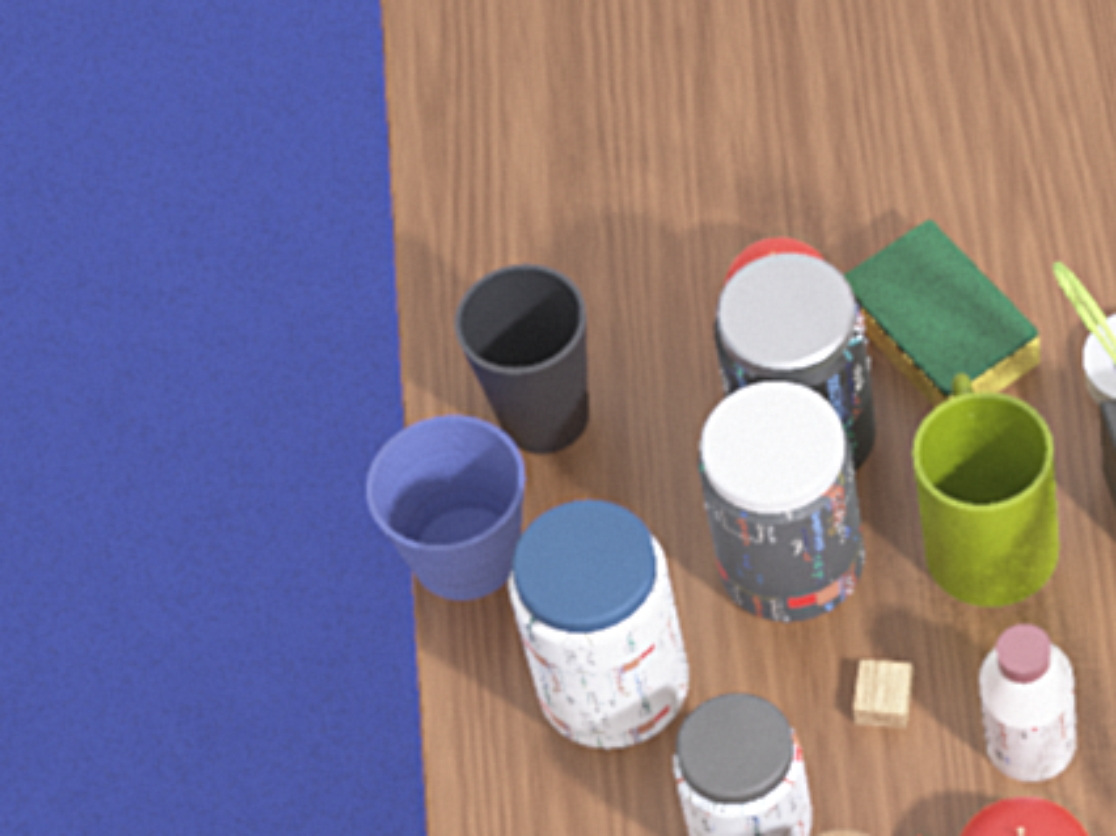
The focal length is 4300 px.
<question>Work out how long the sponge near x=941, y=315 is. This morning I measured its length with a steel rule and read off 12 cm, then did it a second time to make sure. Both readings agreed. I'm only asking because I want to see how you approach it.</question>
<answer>That's given as 12 cm.</answer>
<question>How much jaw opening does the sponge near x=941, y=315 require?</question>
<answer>8 cm wide.</answer>
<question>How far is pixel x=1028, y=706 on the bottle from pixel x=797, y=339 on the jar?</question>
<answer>Straight line: 26 cm.</answer>
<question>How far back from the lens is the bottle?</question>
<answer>The depth is 249 cm.</answer>
